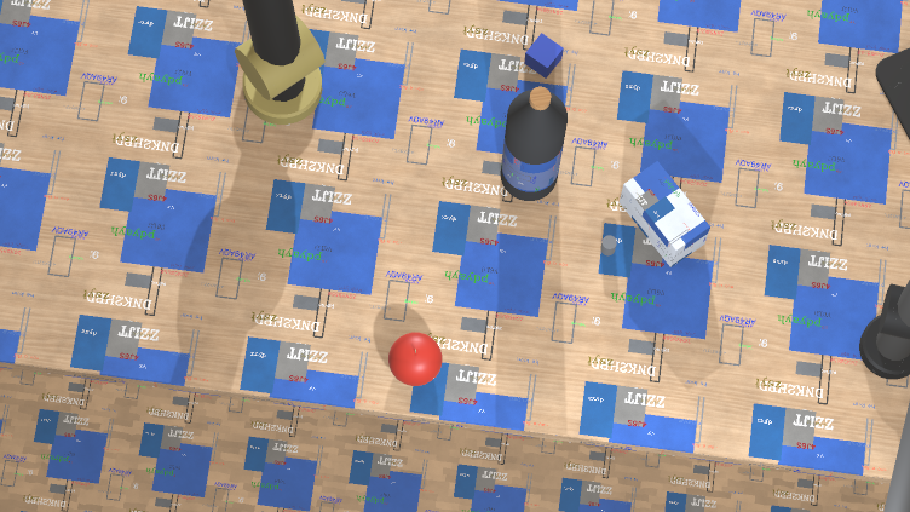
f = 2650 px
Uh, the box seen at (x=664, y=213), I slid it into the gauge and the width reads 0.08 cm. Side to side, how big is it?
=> It looks closer to 0.08 metres, so I'd double-check that 0.08 cm.
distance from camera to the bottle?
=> 3.83 metres
